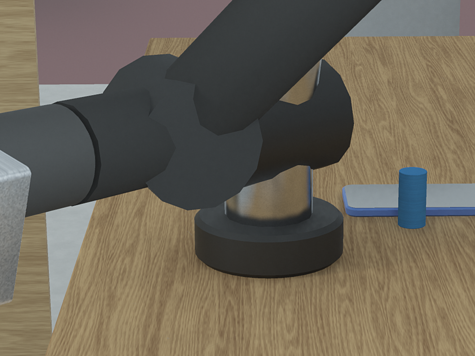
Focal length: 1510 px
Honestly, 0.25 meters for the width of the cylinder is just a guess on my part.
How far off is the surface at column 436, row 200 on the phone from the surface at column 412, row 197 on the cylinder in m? 0.06
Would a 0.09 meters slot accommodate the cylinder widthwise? yes
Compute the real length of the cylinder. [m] 0.05
